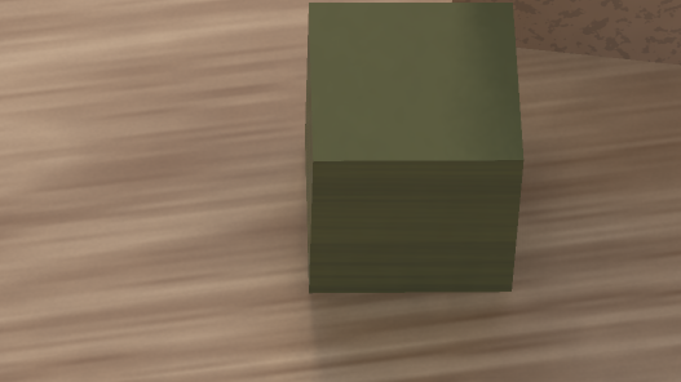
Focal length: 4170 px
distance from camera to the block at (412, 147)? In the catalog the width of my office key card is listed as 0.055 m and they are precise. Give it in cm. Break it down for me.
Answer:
True size: about 3.8 cm
Edges: (305, 147), (522, 147)
Apparent size = 522 - 305 = 217 px
Depth = focal length * true size / apparent size = 4170 * 3.8 / 217 = 73.0 cm
